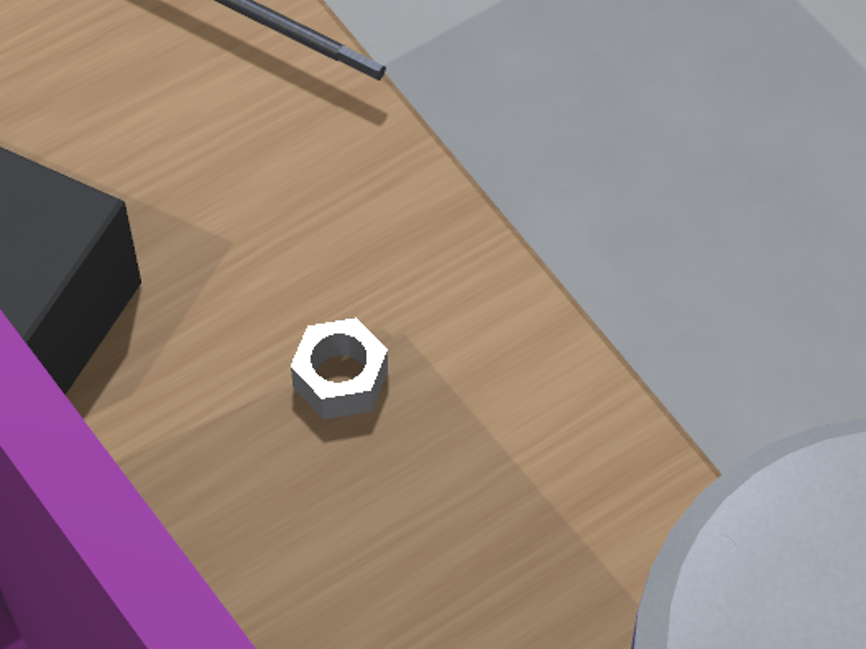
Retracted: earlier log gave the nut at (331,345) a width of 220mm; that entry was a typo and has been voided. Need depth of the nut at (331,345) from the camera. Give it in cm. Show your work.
Real size ≈ 1.8 cm
Endpoints: (293, 376), (387, 360)
Size in the image = √((387 - 293)² + (376 - 360)²) = 95 px
Focal length ≈ 2360 px
Distance = focal length · real size / size in the image = 2360 · 1.8 / 95 = 44.7 cm
